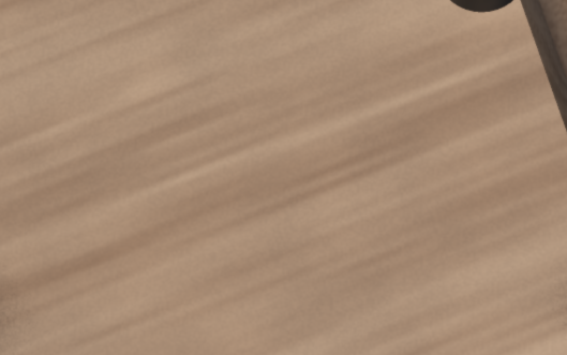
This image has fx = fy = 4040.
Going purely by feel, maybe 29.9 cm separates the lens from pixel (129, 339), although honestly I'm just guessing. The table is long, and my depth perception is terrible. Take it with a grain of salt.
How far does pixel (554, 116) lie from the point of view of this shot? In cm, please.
84.2 cm.
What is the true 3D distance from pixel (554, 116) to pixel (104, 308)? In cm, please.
10.2 cm.
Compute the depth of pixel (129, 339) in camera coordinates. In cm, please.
83 cm.
